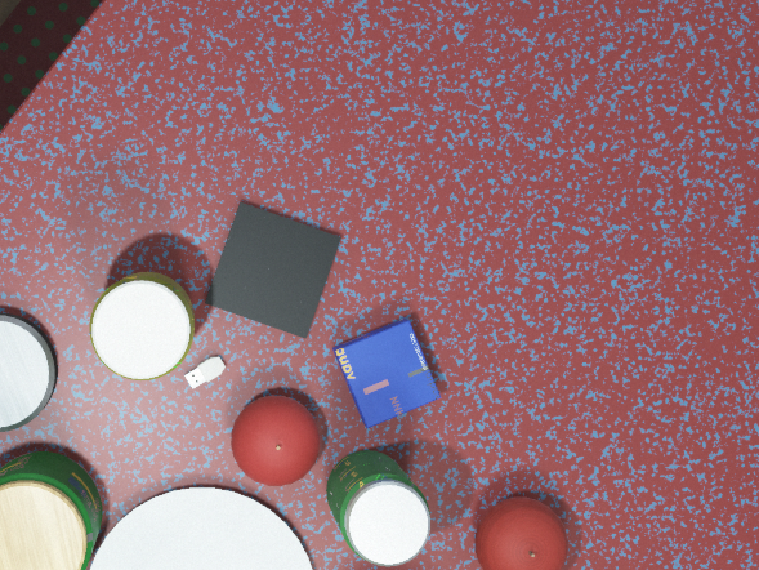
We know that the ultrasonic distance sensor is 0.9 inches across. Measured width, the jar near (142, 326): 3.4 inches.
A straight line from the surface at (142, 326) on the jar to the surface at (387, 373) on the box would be 10.2 inches long.
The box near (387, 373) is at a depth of 58.1 inches.
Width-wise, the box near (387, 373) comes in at 2.9 inches.
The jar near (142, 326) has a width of 3.4 inches.
